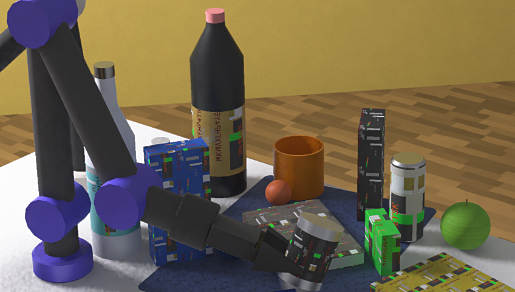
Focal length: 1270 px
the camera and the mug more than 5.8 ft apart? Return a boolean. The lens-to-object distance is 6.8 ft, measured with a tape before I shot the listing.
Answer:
true
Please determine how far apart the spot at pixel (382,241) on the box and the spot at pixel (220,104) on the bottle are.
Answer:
1.2 ft
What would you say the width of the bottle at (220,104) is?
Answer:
0.3 ft
